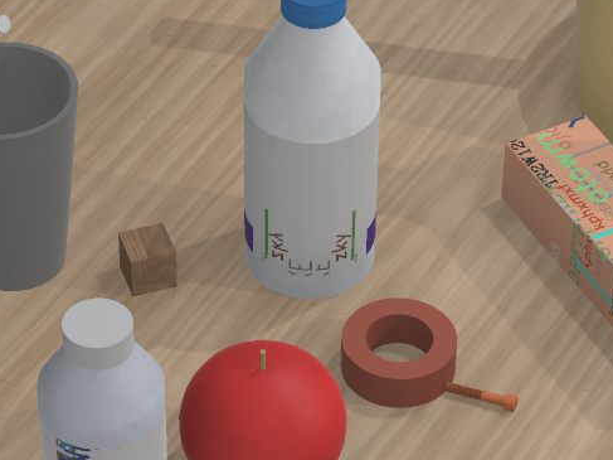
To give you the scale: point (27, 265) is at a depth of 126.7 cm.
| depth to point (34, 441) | 130.2 cm |
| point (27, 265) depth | 126.7 cm |
